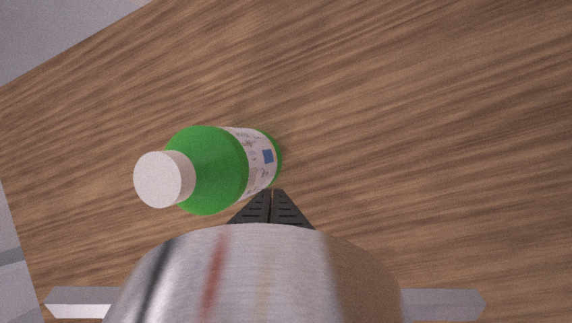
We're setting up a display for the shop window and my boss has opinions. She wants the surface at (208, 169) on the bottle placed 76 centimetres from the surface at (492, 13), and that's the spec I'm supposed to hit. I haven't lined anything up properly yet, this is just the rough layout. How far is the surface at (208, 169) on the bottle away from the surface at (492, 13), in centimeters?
23.1 centimetres
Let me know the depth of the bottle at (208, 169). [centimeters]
16.2 centimetres
